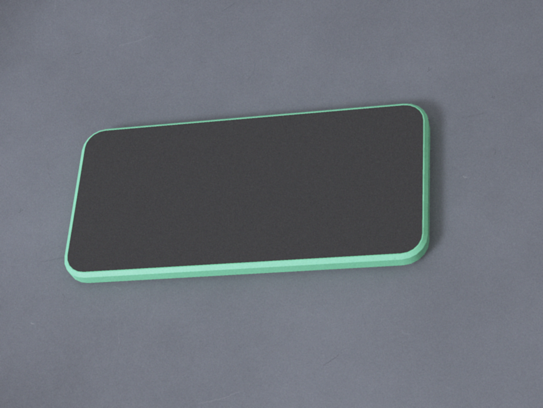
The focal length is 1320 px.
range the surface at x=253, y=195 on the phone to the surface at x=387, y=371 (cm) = 10
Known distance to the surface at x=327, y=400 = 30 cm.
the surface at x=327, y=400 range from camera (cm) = 30
